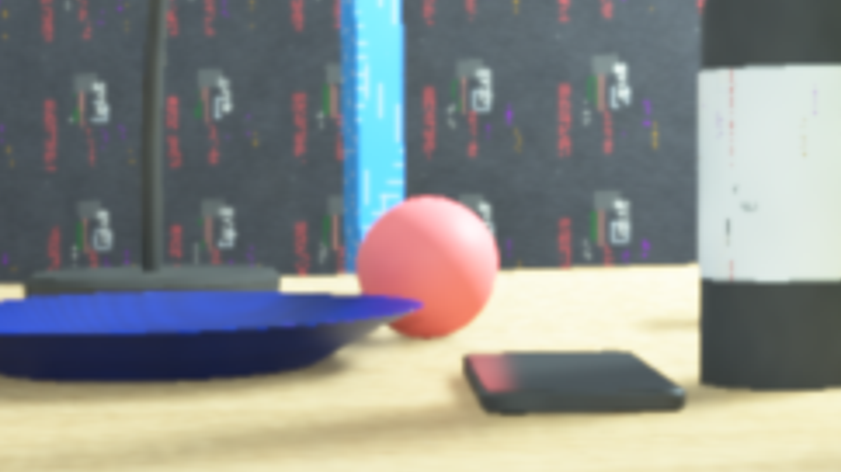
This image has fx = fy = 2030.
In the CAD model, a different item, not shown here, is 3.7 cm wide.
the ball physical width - 6.3 cm.
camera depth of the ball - 93 cm.
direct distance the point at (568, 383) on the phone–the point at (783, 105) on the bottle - 12.7 cm.
